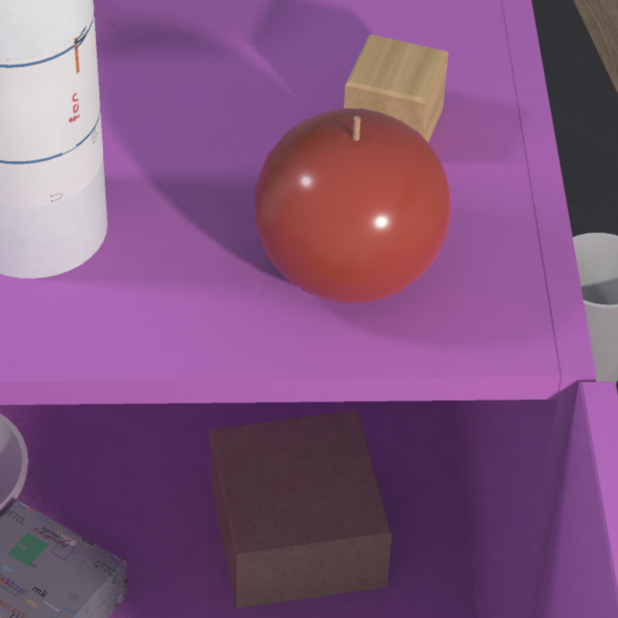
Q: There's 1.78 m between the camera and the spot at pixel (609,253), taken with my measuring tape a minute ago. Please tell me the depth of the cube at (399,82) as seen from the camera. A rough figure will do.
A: The camera is separated from the cube at (399,82) by 0.99 m.
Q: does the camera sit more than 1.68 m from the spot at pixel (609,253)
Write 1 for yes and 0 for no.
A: 1
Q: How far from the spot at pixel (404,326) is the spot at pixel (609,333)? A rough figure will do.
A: In the real scene, the spot at pixel (609,333) and the spot at pixel (404,326) are separated by 0.83 m, point to point.
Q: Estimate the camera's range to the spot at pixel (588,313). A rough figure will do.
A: The distance between the lens and the spot at pixel (588,313) is 1.72 m.
